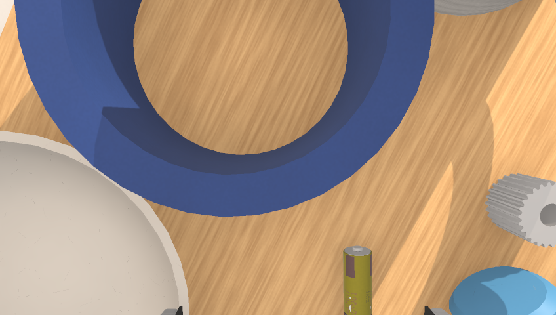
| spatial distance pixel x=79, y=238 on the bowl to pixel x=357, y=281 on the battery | 101 mm |
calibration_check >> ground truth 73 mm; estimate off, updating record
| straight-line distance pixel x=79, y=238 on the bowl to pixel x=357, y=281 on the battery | 73 mm |
